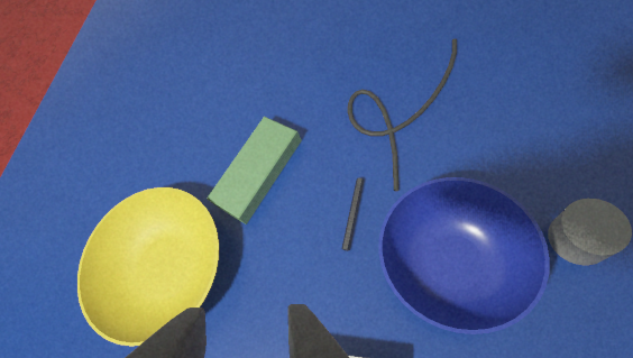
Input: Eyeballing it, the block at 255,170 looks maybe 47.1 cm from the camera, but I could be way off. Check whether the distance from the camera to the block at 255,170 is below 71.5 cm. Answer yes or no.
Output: yes
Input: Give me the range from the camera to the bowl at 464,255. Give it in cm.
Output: 39.7 cm, roughly.
